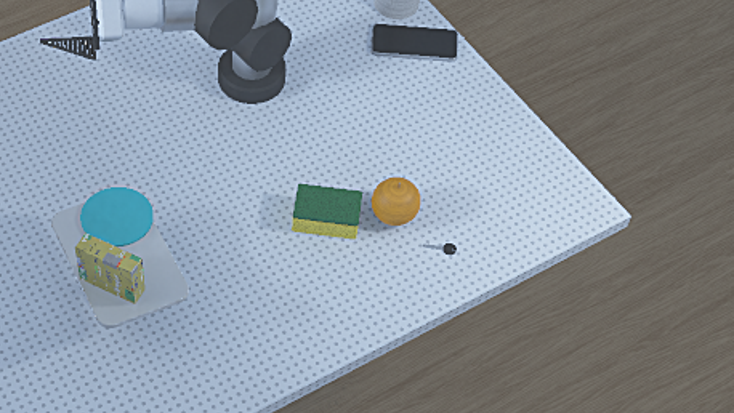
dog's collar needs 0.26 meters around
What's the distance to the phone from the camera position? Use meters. 2.1 meters
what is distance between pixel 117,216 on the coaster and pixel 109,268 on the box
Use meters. 0.14 meters
